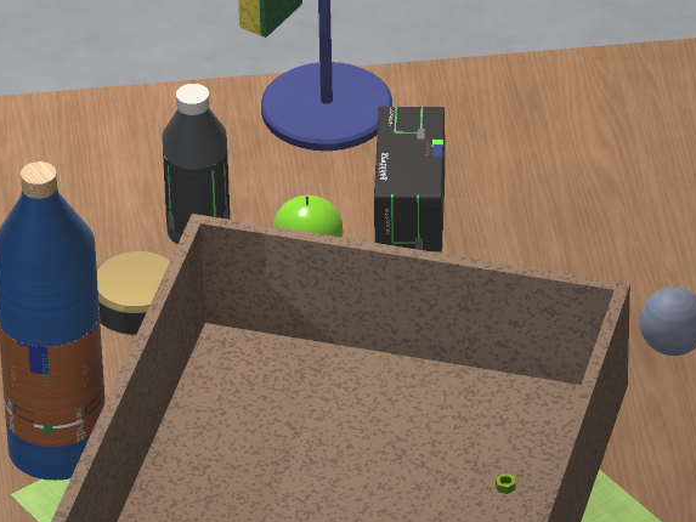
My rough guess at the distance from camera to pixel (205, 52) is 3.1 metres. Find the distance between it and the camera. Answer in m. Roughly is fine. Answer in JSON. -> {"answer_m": 6.3}
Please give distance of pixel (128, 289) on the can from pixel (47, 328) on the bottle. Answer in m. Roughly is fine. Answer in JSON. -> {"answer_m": 0.3}
